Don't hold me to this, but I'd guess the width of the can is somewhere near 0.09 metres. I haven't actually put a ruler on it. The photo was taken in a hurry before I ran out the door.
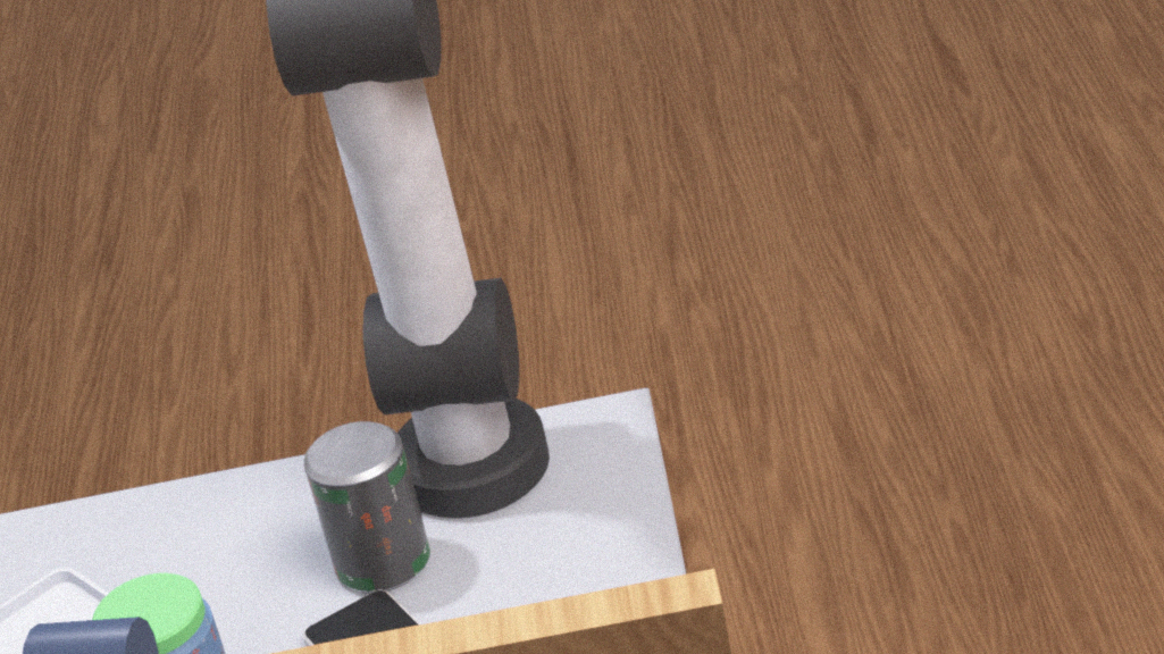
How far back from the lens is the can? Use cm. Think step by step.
True span ≈ 7.3 cm
Edge pixels: (319, 521), (415, 493)
Apparent span = √((415 − 319)² + (521 − 493)²) = 100 px
Focal length ≈ 2480 px
Depth = focal length × true span / apparent span = 2480 × 7.3 / 100 = 181.0 cm
